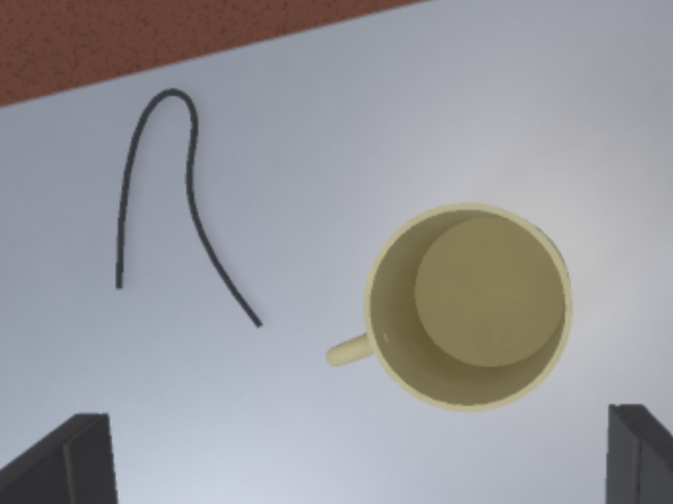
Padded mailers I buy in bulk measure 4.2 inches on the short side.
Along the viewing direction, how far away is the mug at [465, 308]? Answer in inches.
17.1

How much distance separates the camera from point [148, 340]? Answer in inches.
19.6

